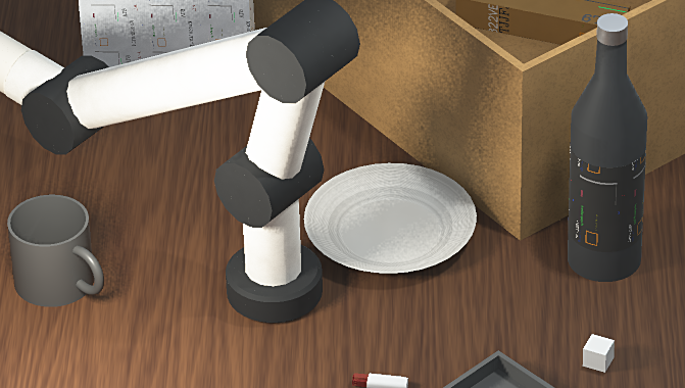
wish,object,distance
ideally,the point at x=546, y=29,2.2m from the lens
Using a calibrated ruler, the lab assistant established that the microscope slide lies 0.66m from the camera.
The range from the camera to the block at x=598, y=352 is 3.3m.
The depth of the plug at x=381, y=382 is 3.3m.
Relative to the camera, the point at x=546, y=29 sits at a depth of 3.7m.
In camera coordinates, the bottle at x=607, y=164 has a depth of 3.3m.
